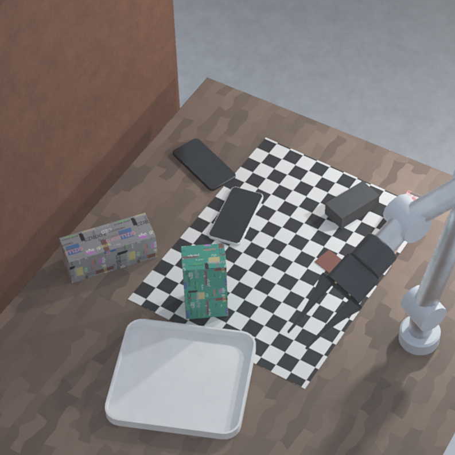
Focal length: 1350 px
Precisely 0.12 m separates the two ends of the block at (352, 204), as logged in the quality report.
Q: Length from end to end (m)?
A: 0.12
